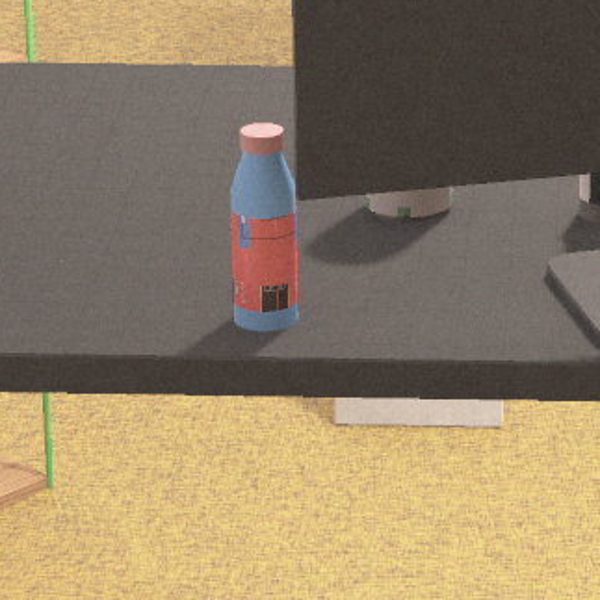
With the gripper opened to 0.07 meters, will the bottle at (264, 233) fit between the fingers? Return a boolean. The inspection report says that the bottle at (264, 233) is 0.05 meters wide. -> True
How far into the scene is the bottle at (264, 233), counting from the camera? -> ~2.71 meters
